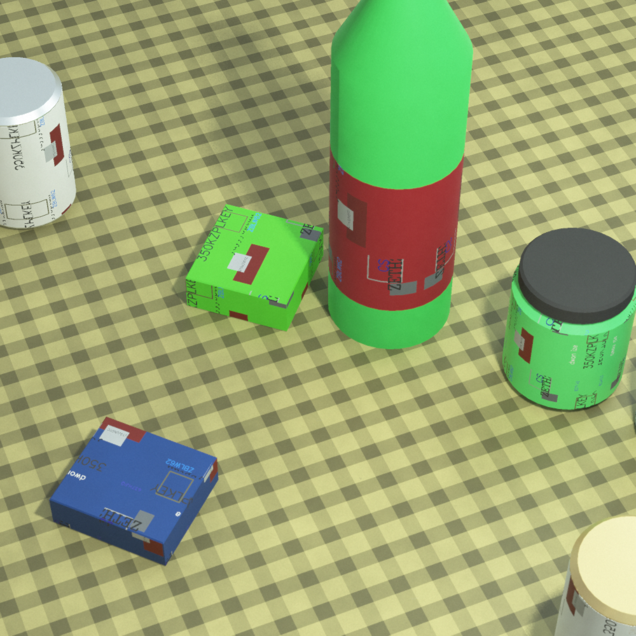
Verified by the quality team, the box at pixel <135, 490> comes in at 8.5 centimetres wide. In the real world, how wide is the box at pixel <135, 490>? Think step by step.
Physical size = 8.5 cm (your figure)
There's nothing to calculate: the width is 8.5 cm.
